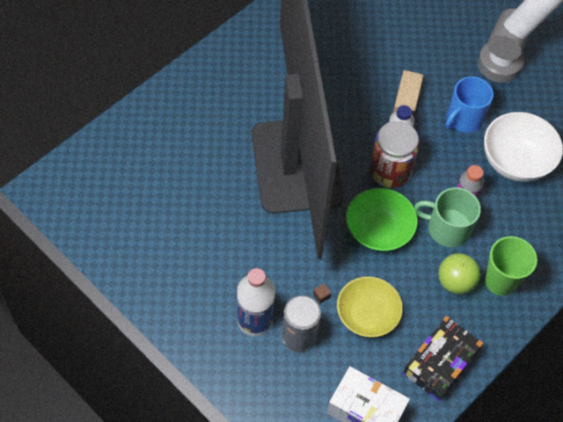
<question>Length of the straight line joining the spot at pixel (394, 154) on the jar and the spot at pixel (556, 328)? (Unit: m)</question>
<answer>That's roughly 0.92 m.</answer>
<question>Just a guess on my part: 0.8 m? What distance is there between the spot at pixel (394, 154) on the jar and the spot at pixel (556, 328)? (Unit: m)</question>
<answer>It's about 0.92 m.</answer>
